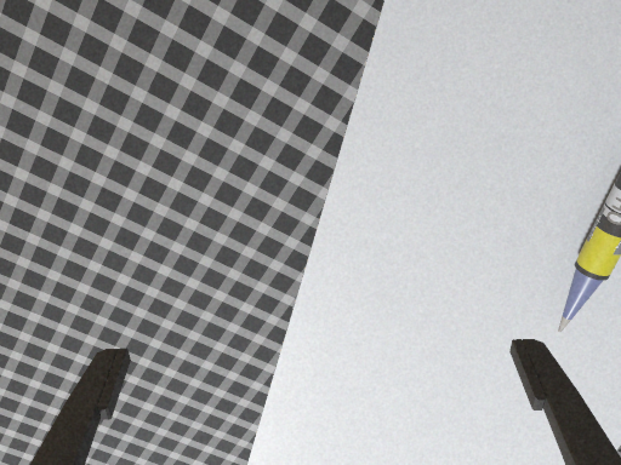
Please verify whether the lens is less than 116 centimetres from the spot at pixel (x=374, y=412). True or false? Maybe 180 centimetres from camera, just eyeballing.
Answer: True.
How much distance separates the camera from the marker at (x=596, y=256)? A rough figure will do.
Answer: Approximately 31 centimetres.
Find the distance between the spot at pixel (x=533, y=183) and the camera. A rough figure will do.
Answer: Approximately 30 centimetres.
